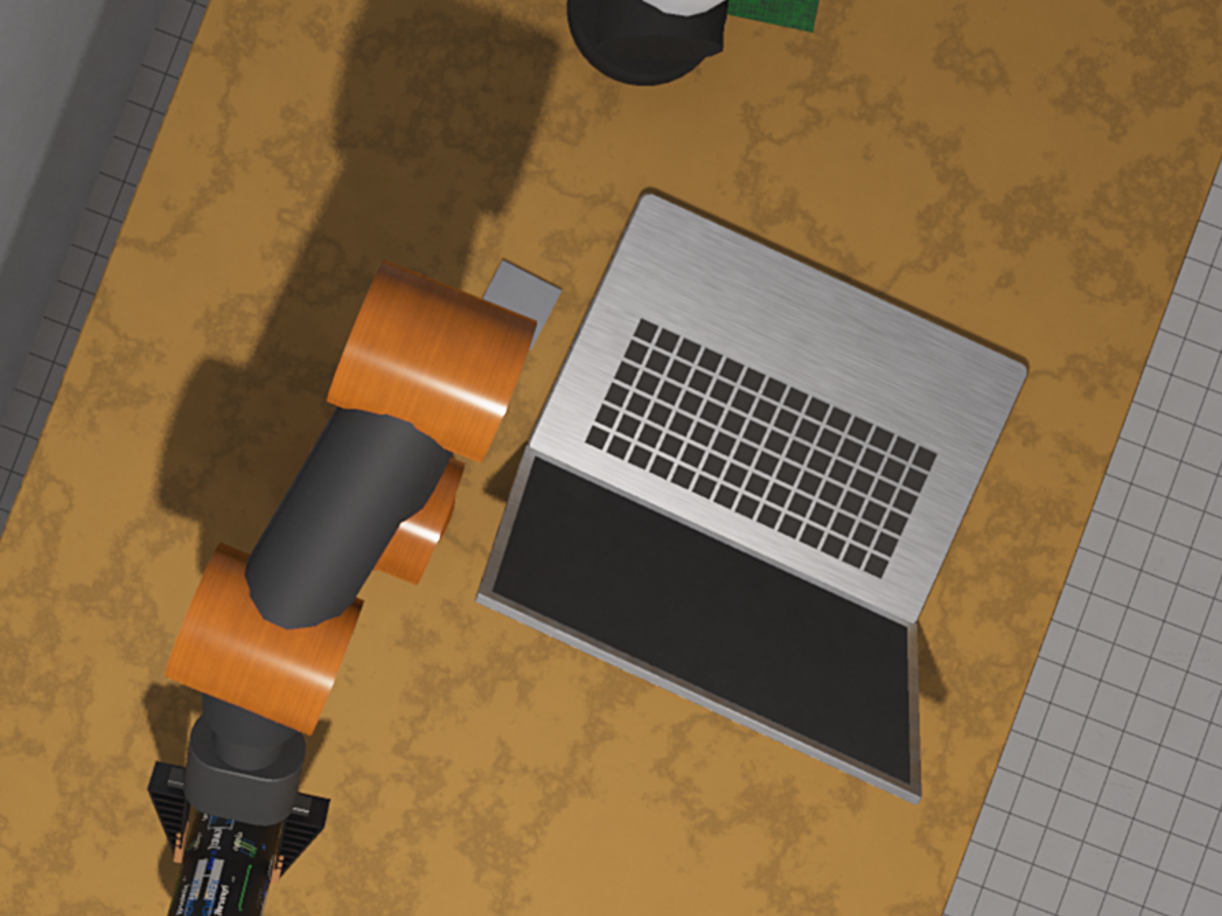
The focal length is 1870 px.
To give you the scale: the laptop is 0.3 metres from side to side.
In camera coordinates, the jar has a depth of 1.2 metres.
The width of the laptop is 0.3 metres.
